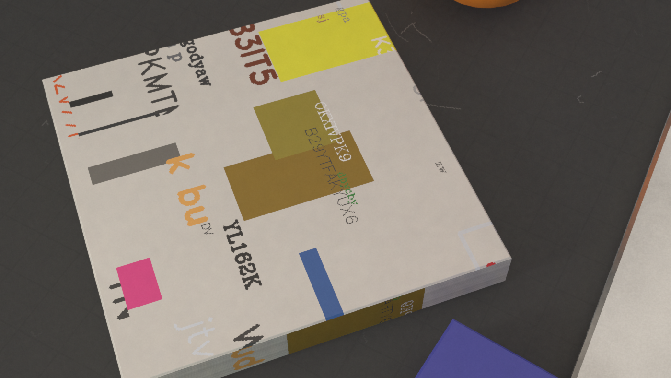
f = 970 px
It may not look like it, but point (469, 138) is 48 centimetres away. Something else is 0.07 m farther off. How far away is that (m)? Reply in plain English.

Going by the figure you gave, it's 0.55 m.

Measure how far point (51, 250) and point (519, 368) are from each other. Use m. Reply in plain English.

The straight-line distance between point (51, 250) and point (519, 368) is 0.216 m.

